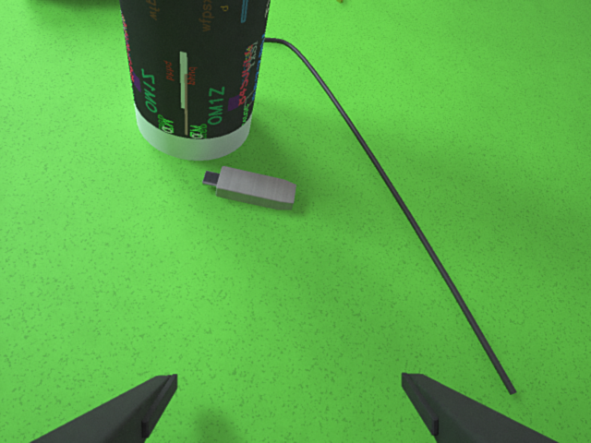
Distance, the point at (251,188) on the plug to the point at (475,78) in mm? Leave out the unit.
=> 201
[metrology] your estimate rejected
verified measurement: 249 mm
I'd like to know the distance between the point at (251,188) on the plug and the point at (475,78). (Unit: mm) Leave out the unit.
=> 249
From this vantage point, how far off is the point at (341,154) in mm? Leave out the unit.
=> 280
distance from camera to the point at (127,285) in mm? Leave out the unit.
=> 201
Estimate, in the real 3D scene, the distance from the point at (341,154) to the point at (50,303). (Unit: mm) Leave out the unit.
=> 189
